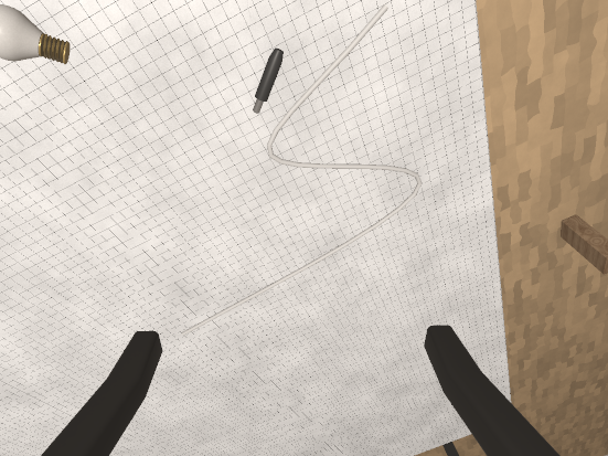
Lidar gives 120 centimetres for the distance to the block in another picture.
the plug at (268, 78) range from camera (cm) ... 28
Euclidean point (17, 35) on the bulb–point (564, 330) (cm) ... 235
